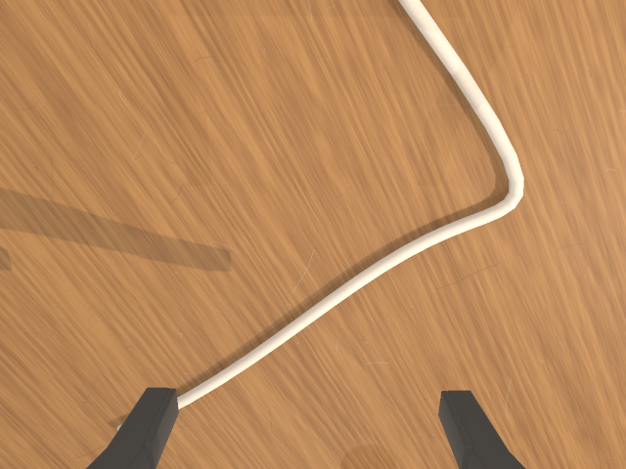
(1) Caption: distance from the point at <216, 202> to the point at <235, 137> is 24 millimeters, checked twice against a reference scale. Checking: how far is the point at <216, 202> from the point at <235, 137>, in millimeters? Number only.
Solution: 24
